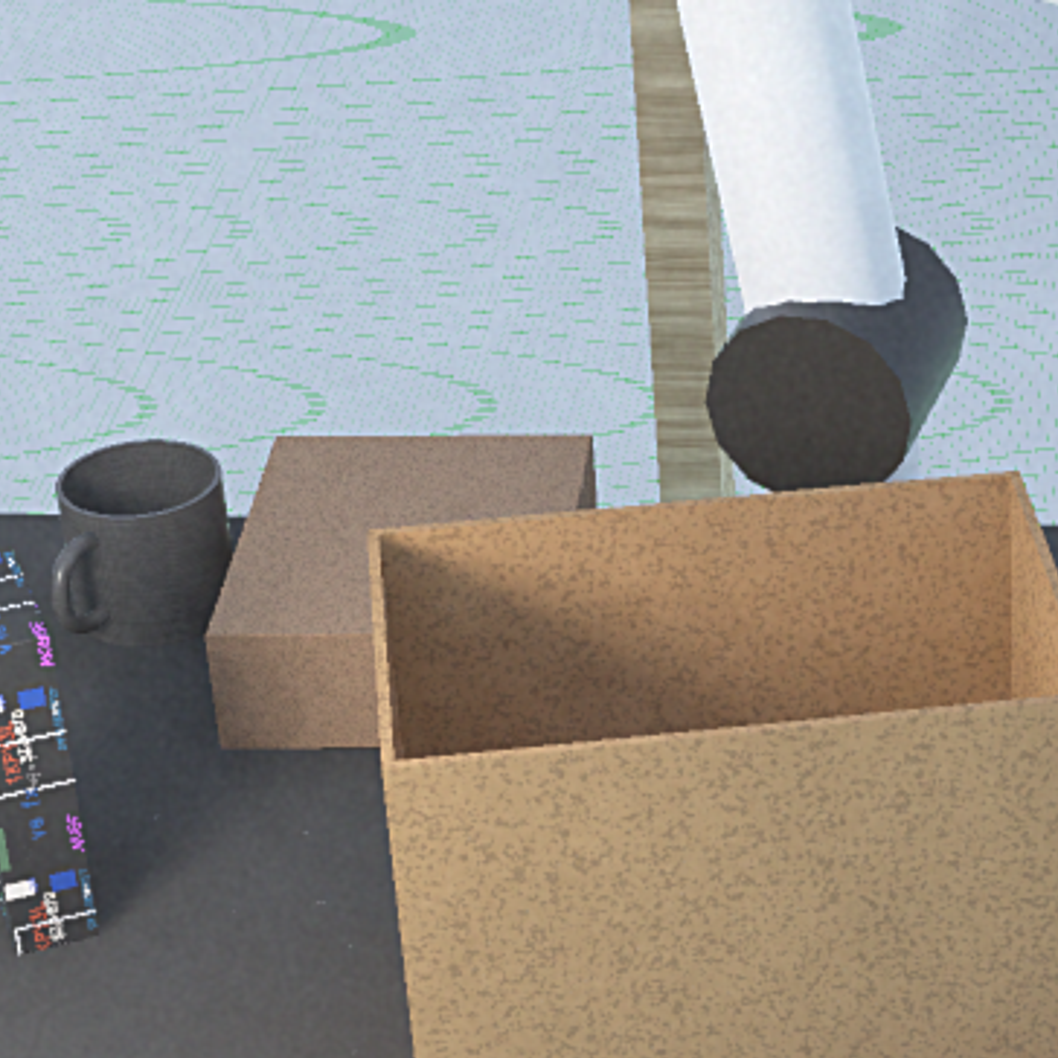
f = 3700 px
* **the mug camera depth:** 6.5 feet.
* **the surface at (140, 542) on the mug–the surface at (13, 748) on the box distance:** 0.9 feet.
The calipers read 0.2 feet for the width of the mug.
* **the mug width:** 0.2 feet.
